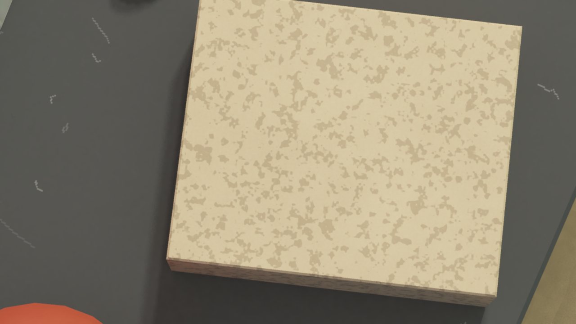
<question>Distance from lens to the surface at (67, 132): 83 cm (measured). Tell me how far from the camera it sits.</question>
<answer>83 cm</answer>
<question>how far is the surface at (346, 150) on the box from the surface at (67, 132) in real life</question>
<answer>13 cm</answer>
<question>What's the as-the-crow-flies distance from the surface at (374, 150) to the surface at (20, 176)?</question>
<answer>16 cm</answer>
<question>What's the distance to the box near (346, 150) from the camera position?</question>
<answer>79 cm</answer>
